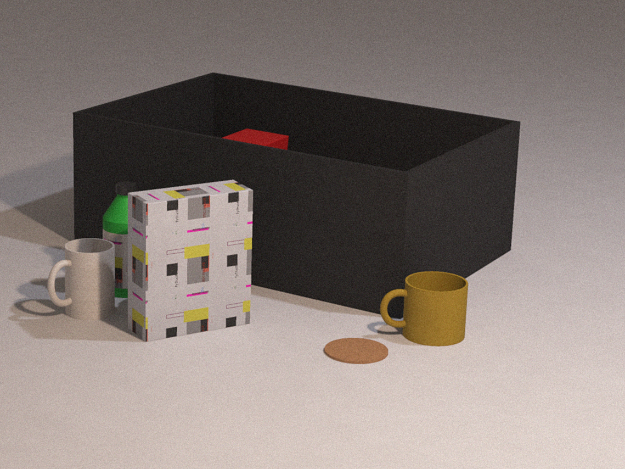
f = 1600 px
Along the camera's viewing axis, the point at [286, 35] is 4.45 metres out.
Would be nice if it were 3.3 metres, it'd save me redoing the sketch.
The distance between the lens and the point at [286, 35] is 4.45 metres.
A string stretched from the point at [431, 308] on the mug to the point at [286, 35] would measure 2.33 metres.
